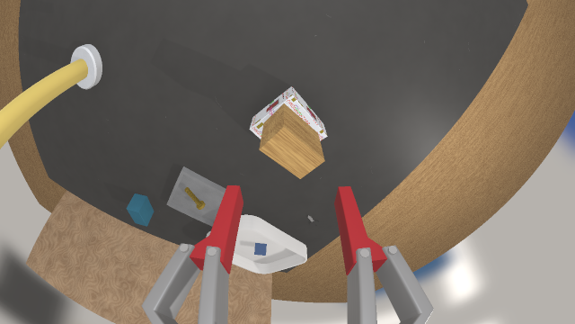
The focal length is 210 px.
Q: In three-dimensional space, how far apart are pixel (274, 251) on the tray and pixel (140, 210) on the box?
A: 16.8 in
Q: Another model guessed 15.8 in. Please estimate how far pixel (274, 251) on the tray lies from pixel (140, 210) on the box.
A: 16.8 in
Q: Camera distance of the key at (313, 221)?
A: 20.4 in
